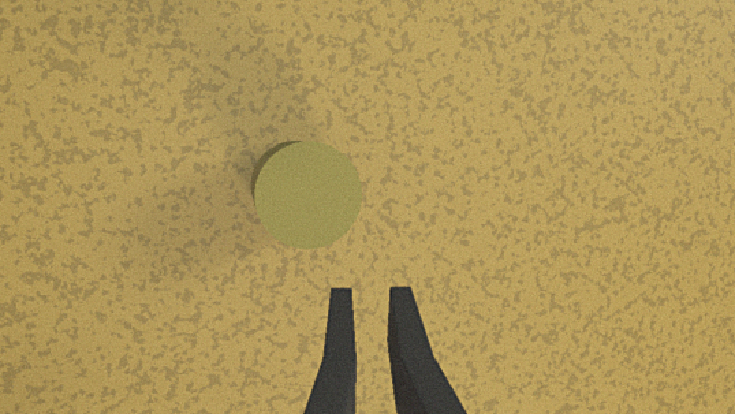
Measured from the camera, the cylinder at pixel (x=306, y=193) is 19.1 cm away.
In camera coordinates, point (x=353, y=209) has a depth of 19.5 cm.
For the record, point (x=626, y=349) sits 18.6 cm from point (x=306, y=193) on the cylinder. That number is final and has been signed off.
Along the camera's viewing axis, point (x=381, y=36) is 23.5 cm out.
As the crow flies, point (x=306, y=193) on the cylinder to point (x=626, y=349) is 18.6 cm.
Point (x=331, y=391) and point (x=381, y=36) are 16.3 cm apart.
